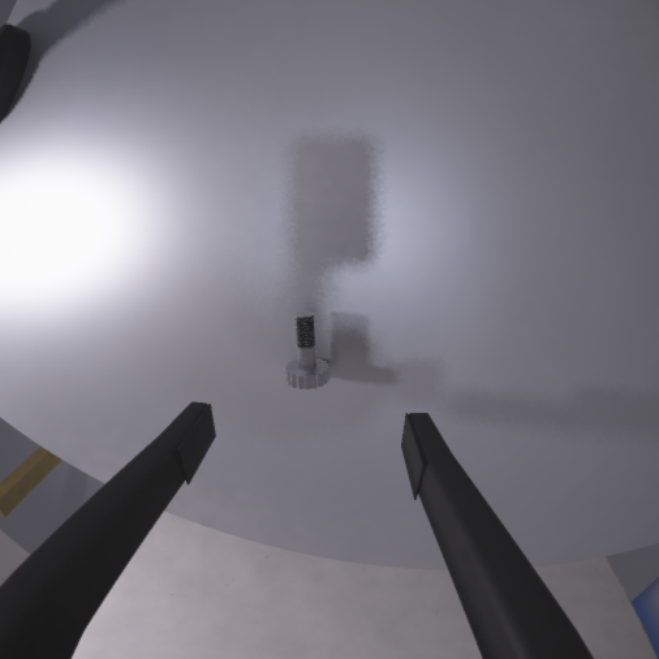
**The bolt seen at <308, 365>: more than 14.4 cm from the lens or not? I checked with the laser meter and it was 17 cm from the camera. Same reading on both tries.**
Yes

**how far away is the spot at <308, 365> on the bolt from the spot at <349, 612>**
67 cm

